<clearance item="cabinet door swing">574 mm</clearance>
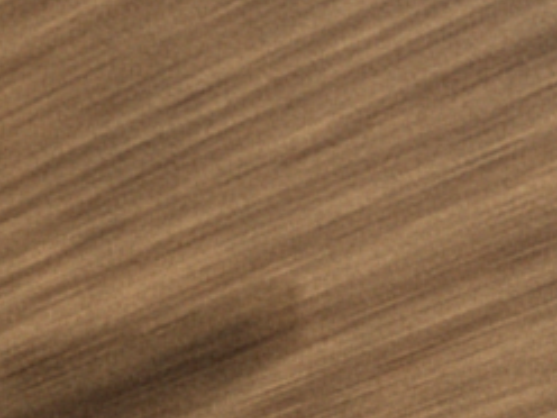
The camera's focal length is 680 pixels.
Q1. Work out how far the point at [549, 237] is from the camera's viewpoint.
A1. 157 mm

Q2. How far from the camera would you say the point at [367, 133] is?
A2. 149 mm

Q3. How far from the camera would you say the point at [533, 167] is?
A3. 151 mm

